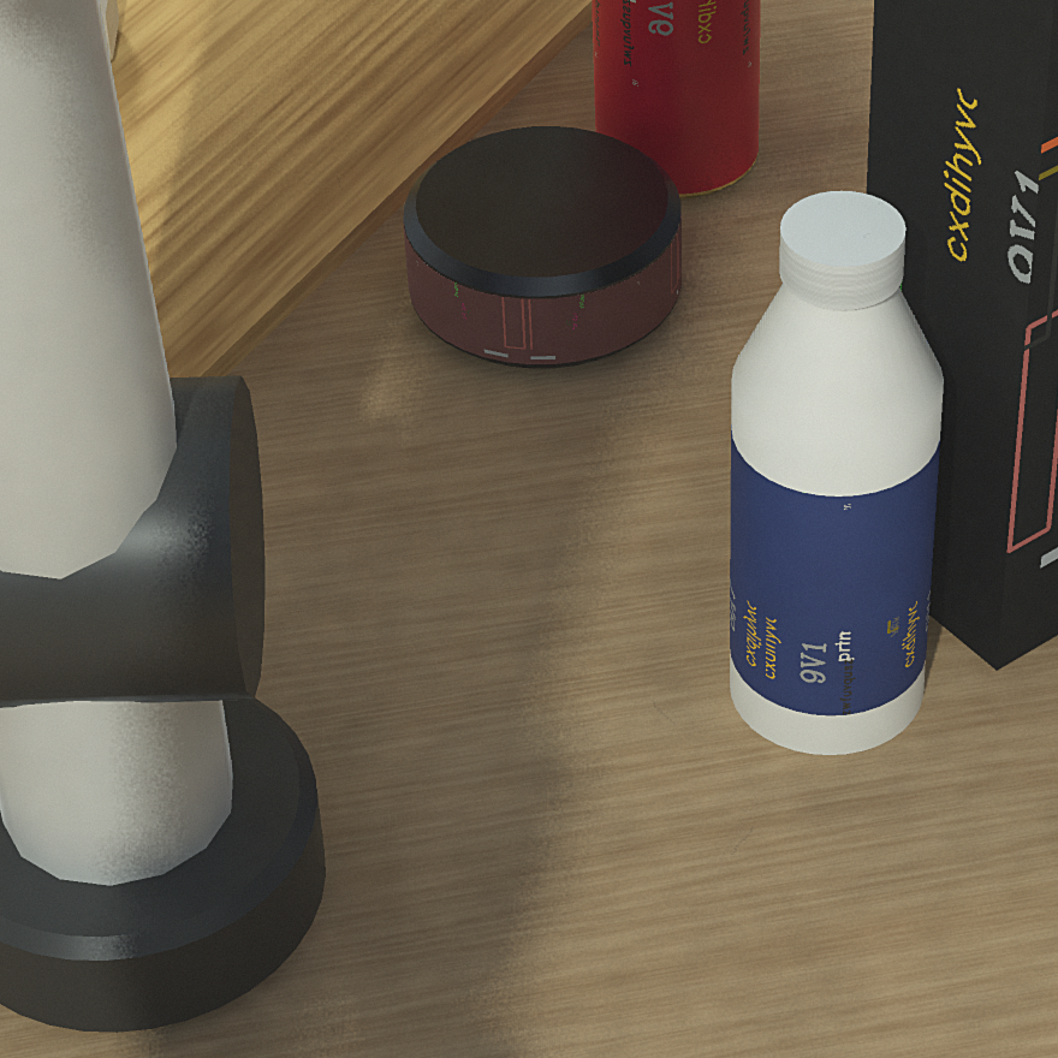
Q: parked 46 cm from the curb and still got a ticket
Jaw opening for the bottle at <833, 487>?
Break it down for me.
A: Depth ≈ 80.9 cm
Edge pixels: (731, 467), (936, 478)
Size in the image = √((936 − 731)² + (478 − 467)²) = 205 px
Focal length ≈ 3230 px
Physical size = depth × size in the image / focal length = 80.9 × 205 / 3230 = 5.1 cm
